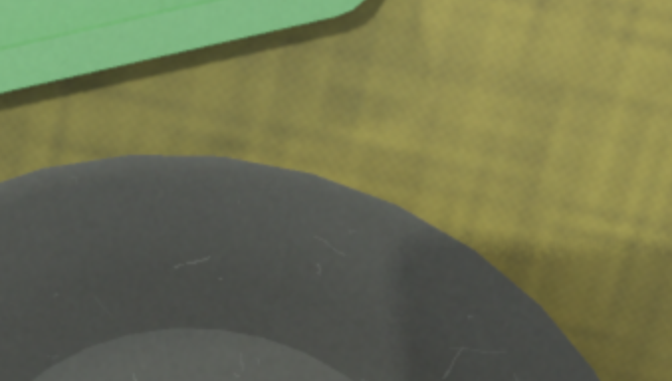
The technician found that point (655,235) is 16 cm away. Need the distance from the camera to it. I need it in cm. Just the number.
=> 16
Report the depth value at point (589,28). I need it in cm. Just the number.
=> 15.3
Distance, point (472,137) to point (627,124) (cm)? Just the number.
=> 2
